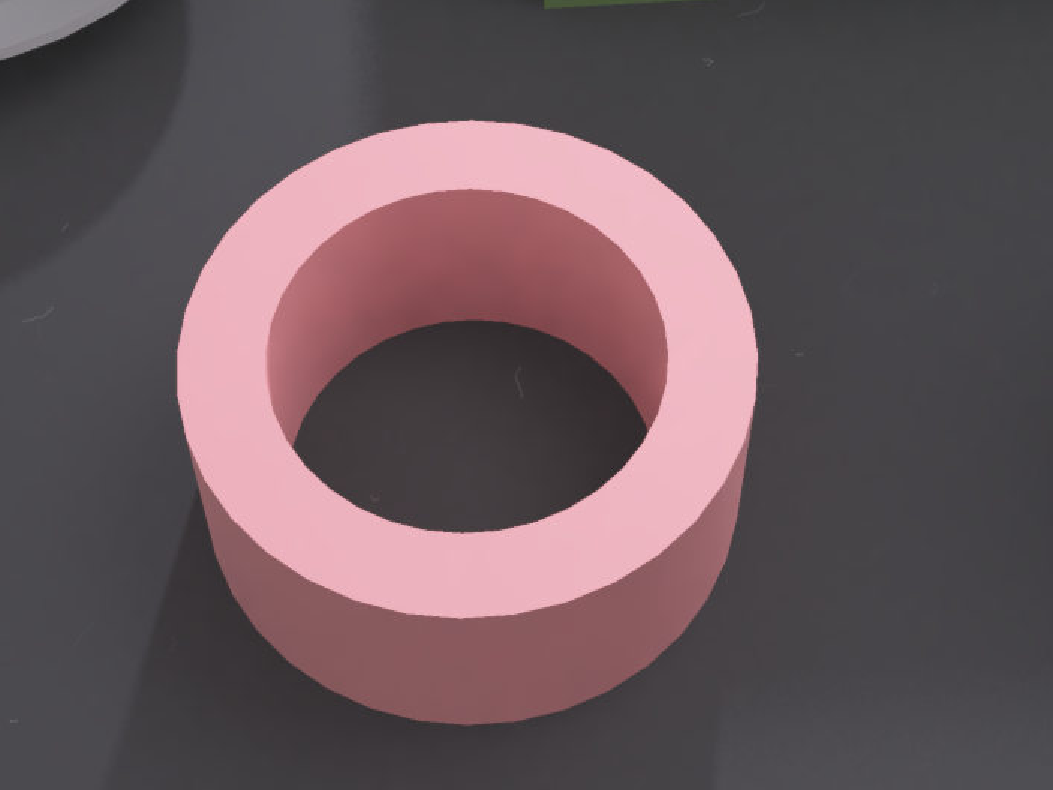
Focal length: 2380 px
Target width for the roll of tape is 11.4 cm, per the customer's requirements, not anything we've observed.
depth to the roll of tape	49 cm
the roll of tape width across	10.7 cm
